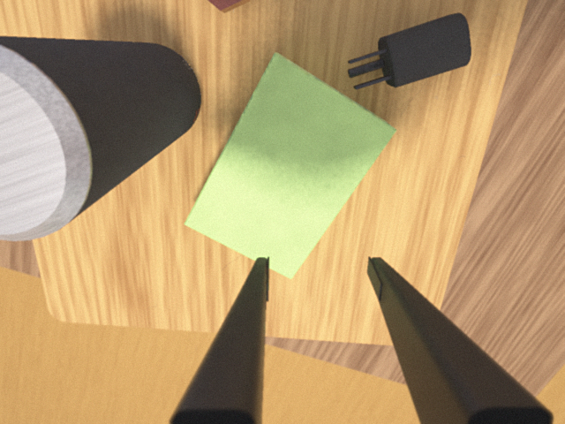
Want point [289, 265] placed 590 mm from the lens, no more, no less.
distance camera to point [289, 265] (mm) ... 223
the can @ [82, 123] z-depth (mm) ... 94
